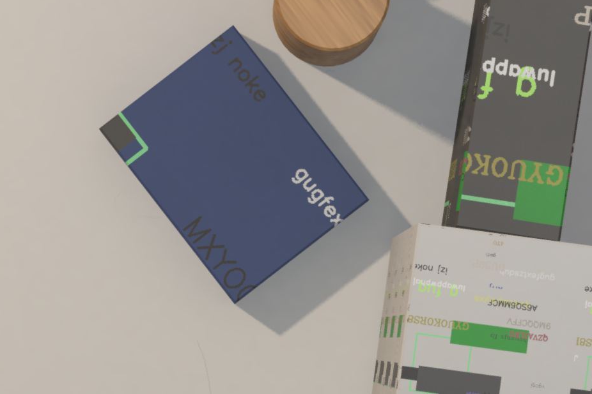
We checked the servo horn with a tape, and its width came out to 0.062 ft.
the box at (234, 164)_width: 0.3 ft.
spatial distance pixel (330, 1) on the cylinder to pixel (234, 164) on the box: 0.3 ft.
